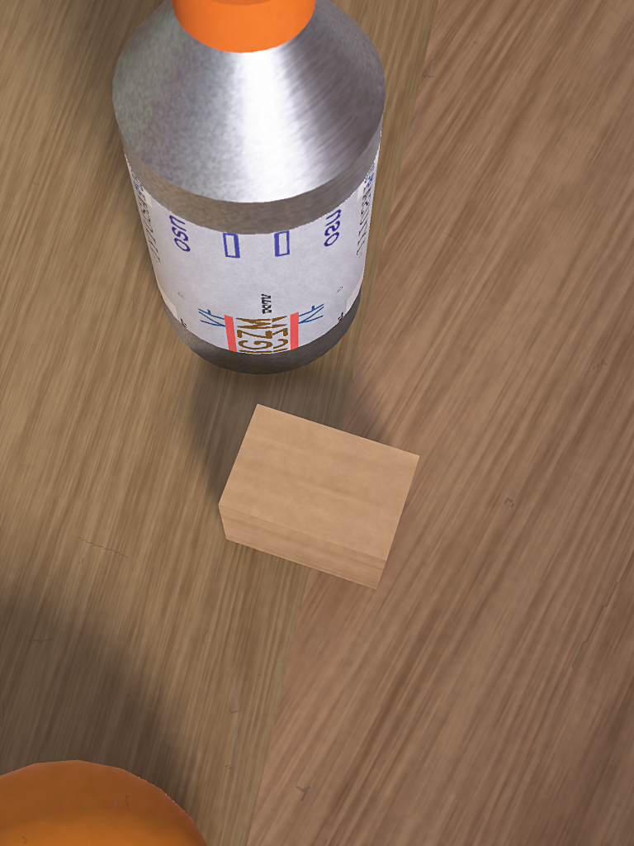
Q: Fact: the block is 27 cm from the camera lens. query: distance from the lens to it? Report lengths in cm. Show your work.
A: Distance from the camera ≈ 27.0 cm, as given
No estimate is needed, so the answer is 27.0 cm.
